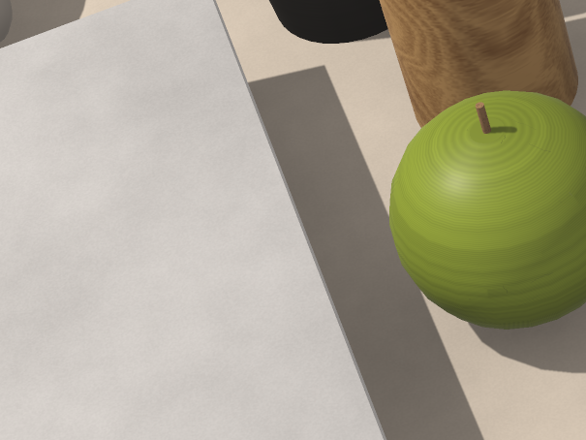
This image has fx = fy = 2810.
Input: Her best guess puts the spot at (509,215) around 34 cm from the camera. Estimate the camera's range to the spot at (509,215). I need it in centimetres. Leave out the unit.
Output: 78.8
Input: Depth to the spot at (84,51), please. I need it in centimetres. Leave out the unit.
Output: 89.5
